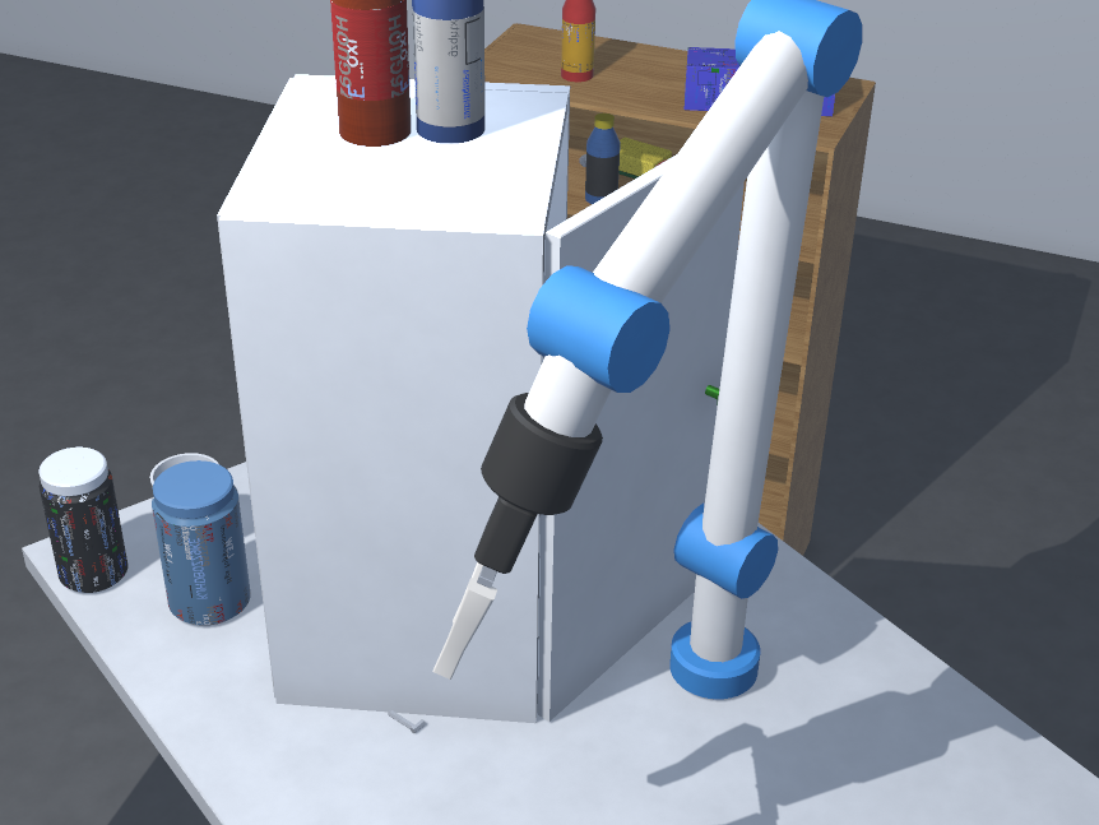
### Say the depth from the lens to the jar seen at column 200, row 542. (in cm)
153 cm.

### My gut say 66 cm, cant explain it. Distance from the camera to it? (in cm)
153 cm.

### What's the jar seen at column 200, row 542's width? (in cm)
8 cm.

